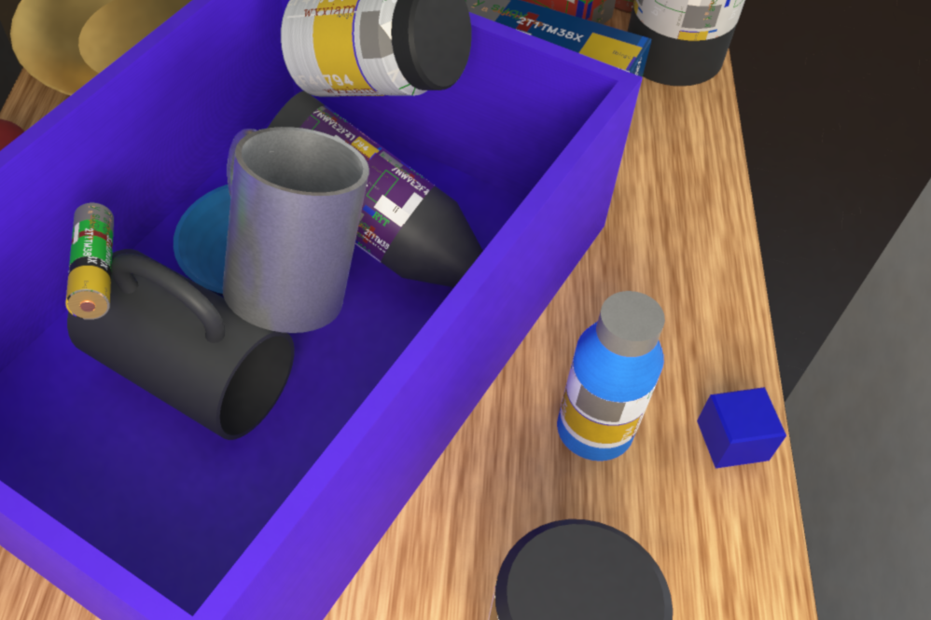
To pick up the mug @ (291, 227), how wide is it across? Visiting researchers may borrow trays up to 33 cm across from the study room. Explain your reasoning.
Distance from the camera ≈ 45.6 cm
Opposite edges: (230, 218), (354, 242)
Size in the image = √((354 − 230)² + (242 − 218)²) = 126 px
Focal length ≈ 900 px
Real size = distance from the camera × size in the image ÷ focal length = 45.6 × 126 ÷ 900 = 6.4 cm
